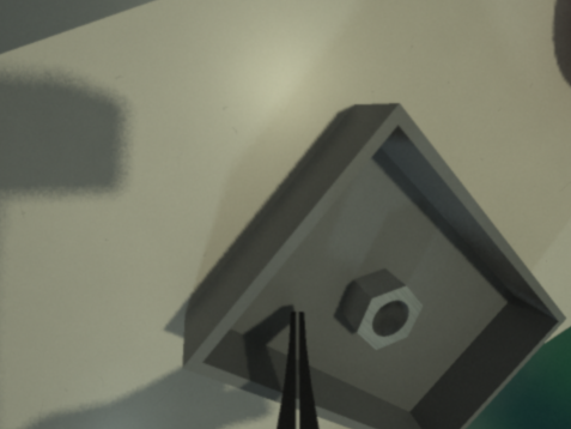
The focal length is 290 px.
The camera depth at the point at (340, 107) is 12 cm.
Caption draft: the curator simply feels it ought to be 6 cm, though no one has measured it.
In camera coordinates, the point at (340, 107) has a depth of 12 cm.
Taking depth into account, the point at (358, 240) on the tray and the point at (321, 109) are 6 cm apart.
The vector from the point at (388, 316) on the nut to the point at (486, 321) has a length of 9 cm.
